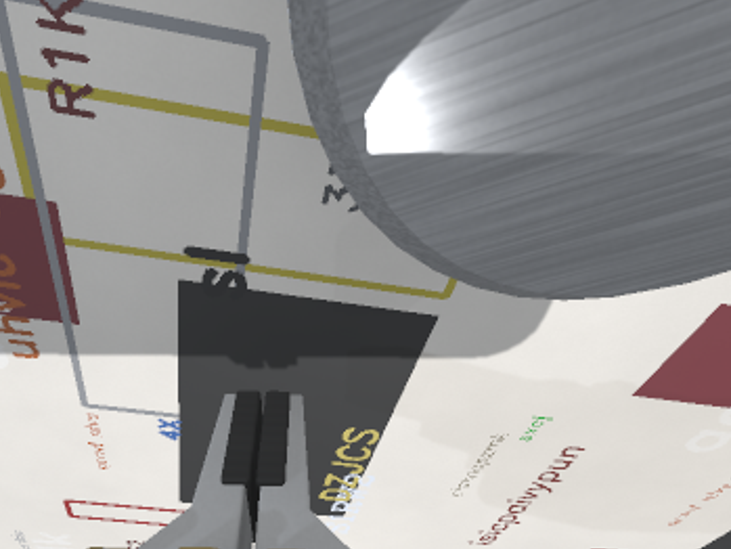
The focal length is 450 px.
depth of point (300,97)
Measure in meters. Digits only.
0.082

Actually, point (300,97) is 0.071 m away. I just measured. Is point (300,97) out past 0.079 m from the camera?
no

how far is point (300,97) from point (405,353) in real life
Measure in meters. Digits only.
0.063

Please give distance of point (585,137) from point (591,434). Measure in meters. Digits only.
0.112

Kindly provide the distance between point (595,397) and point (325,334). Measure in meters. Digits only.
0.074

